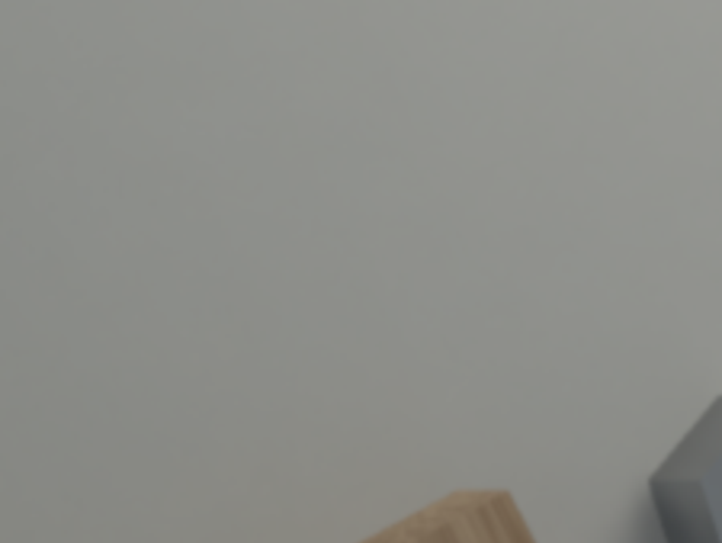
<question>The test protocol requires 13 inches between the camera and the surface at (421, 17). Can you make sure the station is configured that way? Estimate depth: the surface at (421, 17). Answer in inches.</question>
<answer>9.8 inches.</answer>
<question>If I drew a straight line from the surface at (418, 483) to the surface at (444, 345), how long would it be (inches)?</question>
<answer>1 inch.</answer>
